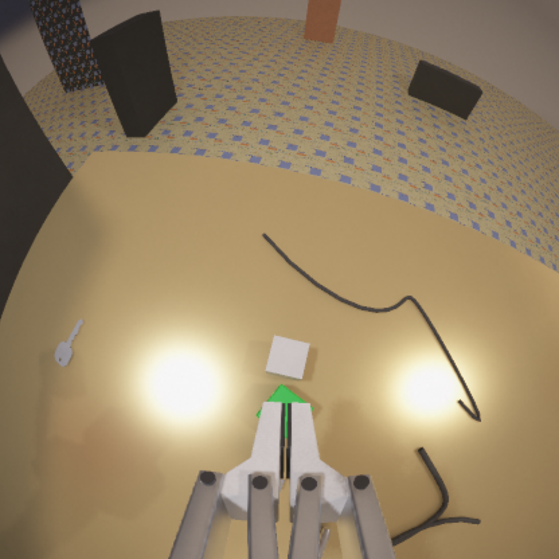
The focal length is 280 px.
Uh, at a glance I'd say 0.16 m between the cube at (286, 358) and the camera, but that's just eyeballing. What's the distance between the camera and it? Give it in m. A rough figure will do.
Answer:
0.21
